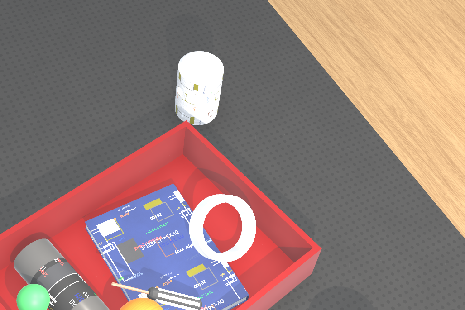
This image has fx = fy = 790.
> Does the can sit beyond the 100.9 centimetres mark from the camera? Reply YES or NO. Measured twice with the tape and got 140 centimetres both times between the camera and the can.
YES
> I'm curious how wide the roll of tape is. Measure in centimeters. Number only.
11.3
